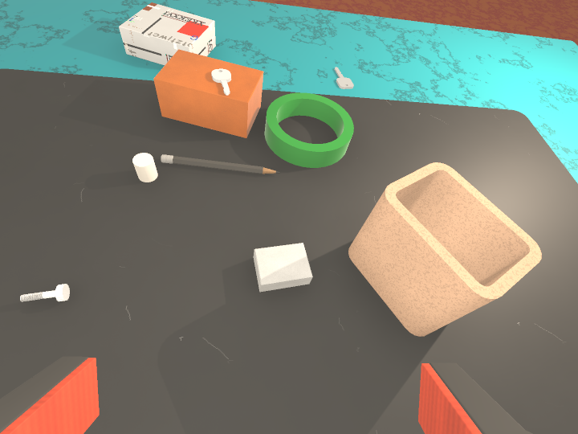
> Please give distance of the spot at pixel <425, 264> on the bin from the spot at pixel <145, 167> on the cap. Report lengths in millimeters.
244 mm.
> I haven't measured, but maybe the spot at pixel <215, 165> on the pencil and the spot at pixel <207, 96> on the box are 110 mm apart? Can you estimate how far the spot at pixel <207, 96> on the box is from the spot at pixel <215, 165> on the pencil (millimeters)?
70 mm.
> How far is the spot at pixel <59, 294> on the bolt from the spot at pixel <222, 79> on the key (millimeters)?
240 mm.
